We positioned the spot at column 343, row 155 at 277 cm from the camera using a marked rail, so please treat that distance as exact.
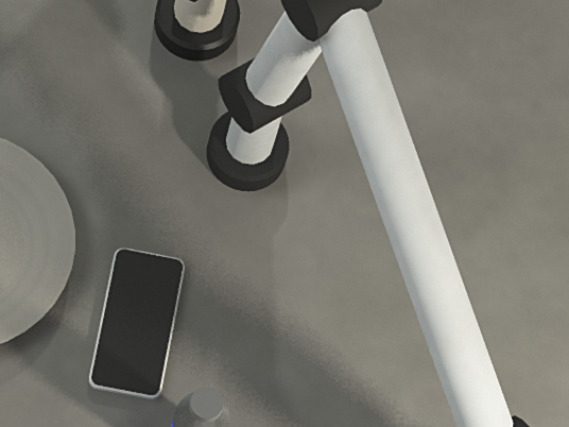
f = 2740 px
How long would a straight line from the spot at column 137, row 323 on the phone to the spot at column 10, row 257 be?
~14 cm
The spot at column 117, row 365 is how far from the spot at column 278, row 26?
~42 cm
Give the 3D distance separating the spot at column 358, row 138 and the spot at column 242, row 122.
~29 cm
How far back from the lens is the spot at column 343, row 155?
277 cm
